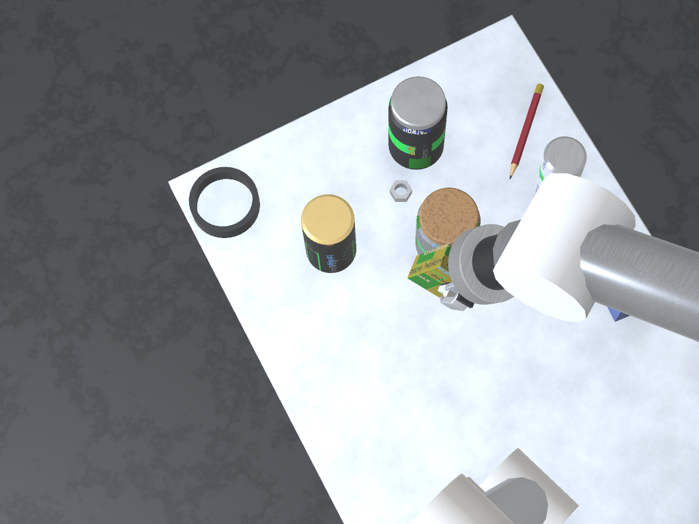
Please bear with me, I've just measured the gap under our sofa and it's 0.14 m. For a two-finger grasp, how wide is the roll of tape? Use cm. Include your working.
Depth ≈ 180.9 cm
Edge pixels: (190, 210), (257, 194)
Size in pixels = √((257 − 190)² + (210 − 194)²) = 69 px
Focal length ≈ 1380 px
Actual size = depth × size in pixels / focal length = 180.9 × 69 / 1380 = 9.0 cm
